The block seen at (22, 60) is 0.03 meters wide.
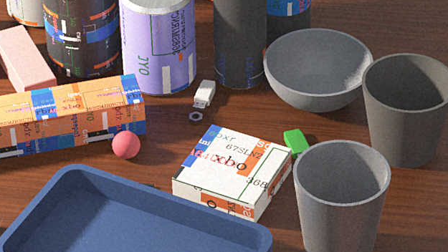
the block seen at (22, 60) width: 0.03 meters
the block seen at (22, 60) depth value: 1.17 meters
